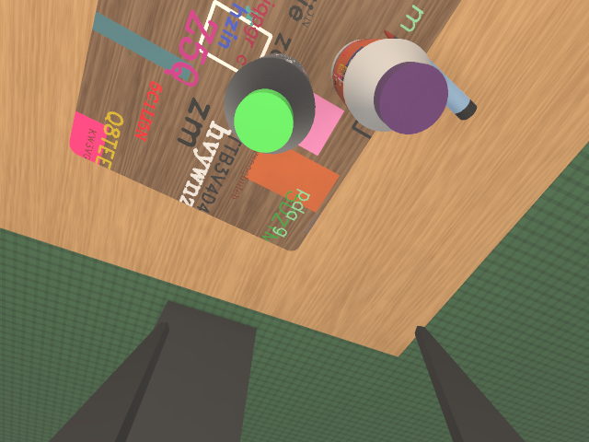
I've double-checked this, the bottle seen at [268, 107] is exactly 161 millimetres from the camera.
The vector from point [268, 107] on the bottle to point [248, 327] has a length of 1439 millimetres.
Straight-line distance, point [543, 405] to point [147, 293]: 2125 millimetres.
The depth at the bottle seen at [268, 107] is 161 millimetres.
